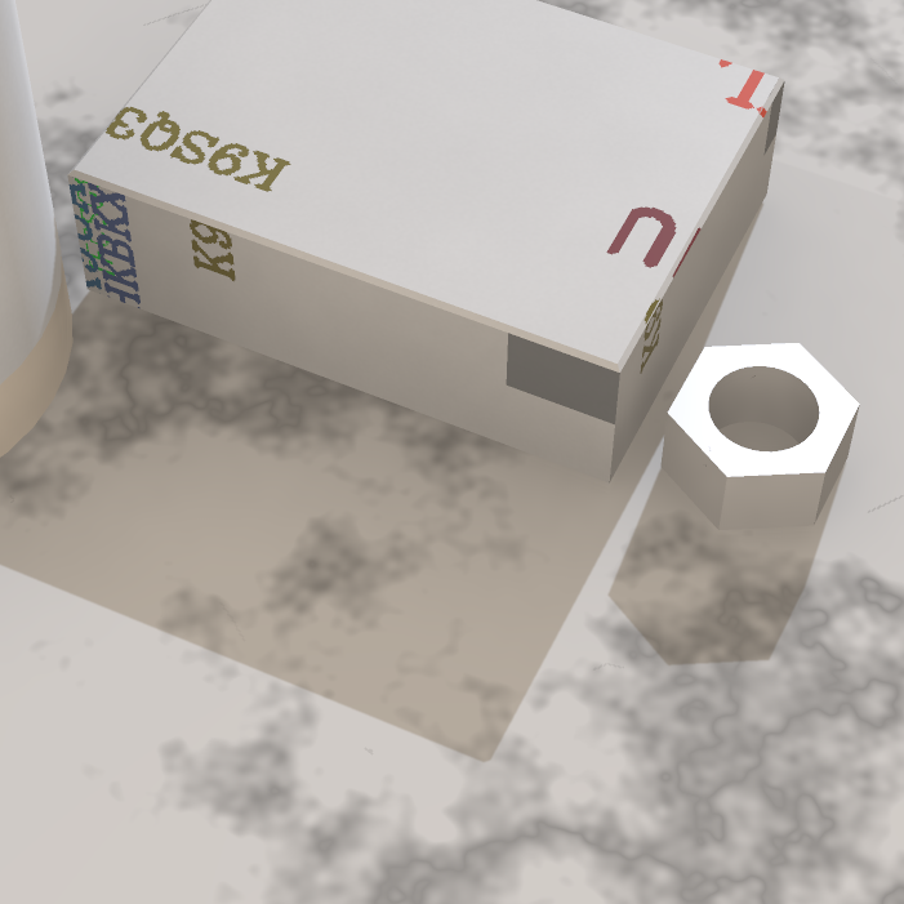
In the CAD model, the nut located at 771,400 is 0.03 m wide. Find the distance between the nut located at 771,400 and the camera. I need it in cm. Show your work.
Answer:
Actual size ≈ 3.0 cm (from the question)
Opposite edges: (677, 395), (837, 475)
Apparent size = √((837 - 677)² + (475 - 395)²) = 179 px
Focal length ≈ 2330 px
Distance from the camera = focal length · actual size / apparent size = 2330 · 3.0 / 179 = 39.1 cm
